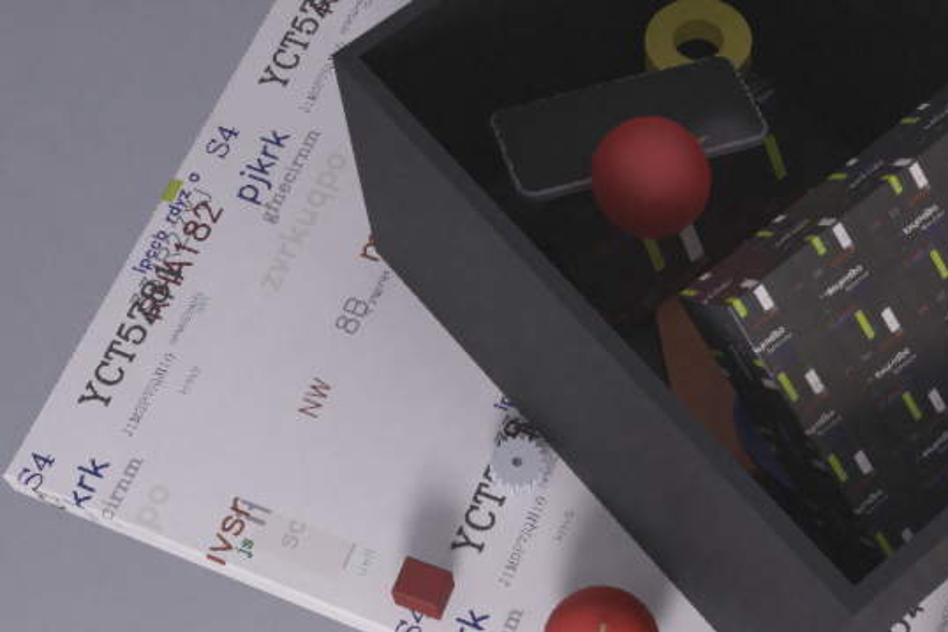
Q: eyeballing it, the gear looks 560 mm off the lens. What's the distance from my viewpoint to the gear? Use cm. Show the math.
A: Real size ≈ 3.2 cm
Endpoints: (490, 465), (543, 465)
Size in pixels = 543 - 490 = 53 px
Focal length ≈ 1620 px
Depth = focal length × real size / size in pixels = 1620 × 3.2 / 53 = 97.8 cm
